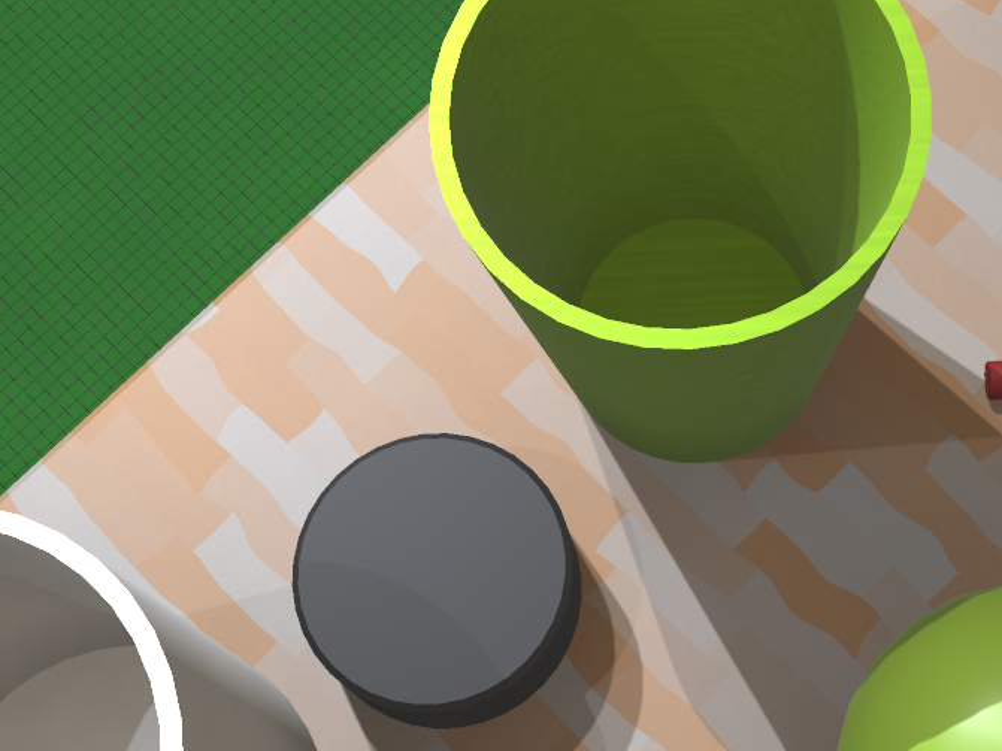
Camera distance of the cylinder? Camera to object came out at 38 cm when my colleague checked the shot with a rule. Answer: You said it's 38 cm.
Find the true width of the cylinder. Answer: 5.3 cm
